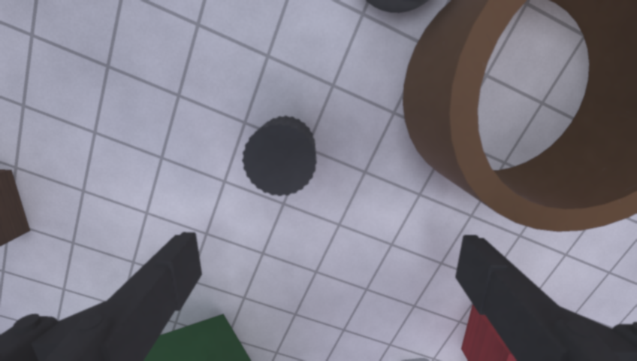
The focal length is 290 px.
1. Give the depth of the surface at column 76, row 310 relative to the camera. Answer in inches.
6.5 inches
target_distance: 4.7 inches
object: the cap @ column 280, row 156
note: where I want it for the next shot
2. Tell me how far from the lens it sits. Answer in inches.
4.3 inches
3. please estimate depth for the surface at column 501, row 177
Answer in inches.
5.3 inches
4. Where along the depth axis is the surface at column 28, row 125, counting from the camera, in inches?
5.3 inches
